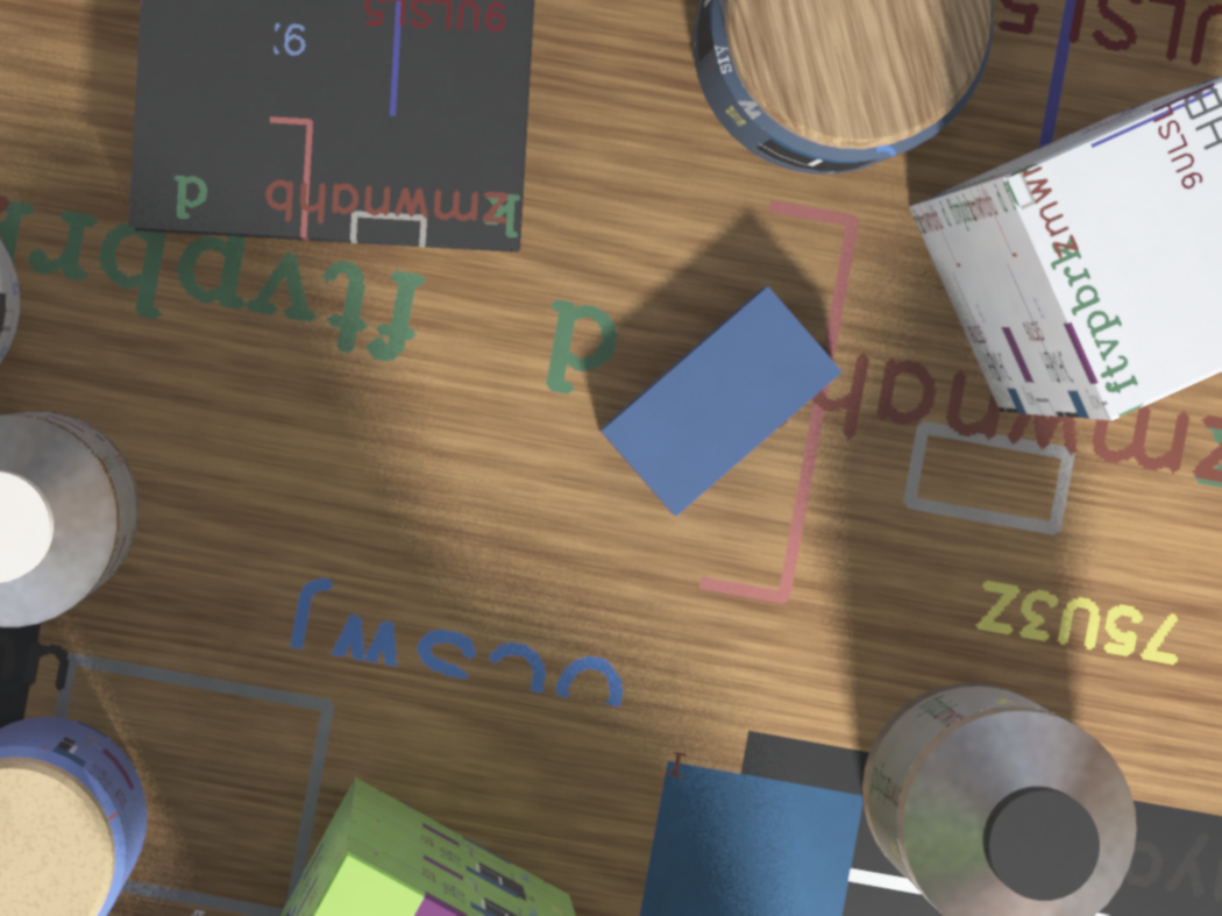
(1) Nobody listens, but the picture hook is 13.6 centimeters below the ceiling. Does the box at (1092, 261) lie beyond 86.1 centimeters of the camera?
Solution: yep
